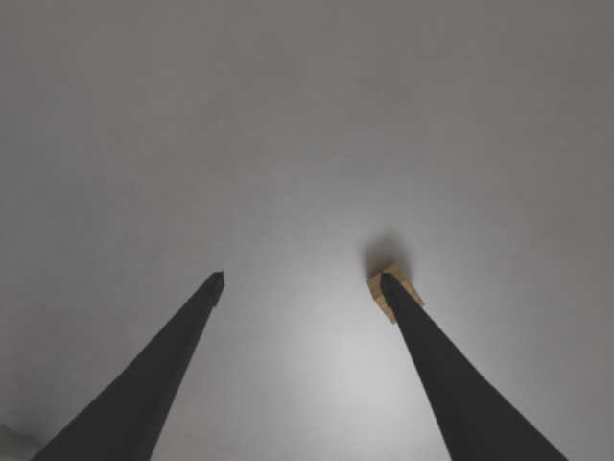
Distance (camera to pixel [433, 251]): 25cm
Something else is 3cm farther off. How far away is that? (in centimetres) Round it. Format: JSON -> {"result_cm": 28}
